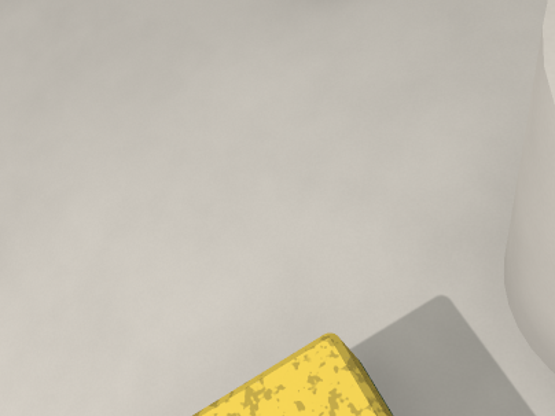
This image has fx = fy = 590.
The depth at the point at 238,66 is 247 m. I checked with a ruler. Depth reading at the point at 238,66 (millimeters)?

About 247 millimeters, going by the photo. Is 247 m a typo?

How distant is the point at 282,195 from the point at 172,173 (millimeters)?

around 48 millimeters

